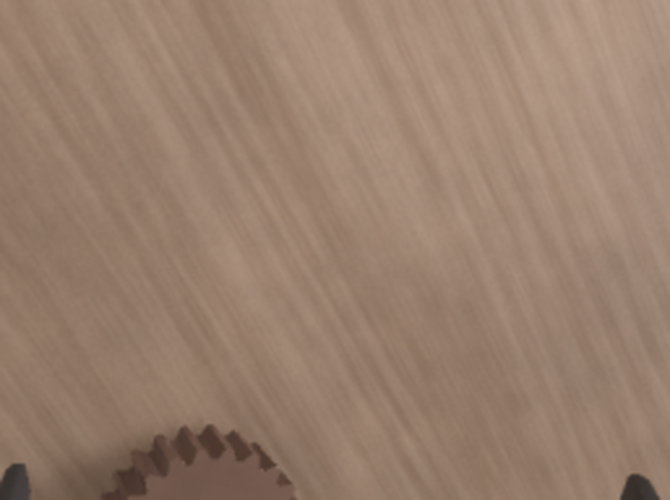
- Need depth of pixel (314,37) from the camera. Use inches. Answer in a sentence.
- The camera is separated from pixel (314,37) by 7.2 in.
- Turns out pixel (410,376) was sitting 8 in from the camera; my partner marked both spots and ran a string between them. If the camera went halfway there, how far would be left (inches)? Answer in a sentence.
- That would be 4 in.
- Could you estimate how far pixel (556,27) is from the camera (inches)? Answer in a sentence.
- Relative to the camera, pixel (556,27) sits at a depth of 7.9 in.
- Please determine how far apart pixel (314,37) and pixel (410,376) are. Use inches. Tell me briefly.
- Straight-line distance, pixel (314,37) to pixel (410,376): 2.6 in.
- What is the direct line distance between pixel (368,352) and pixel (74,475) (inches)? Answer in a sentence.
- Going straight from pixel (368,352) to pixel (74,475) covers 2.3 in.
